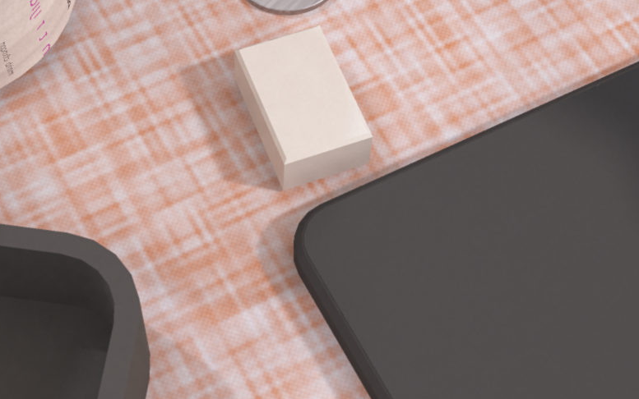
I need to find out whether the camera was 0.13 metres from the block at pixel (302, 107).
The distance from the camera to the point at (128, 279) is 0.232 metres.
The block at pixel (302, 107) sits 0.268 metres from the camera.
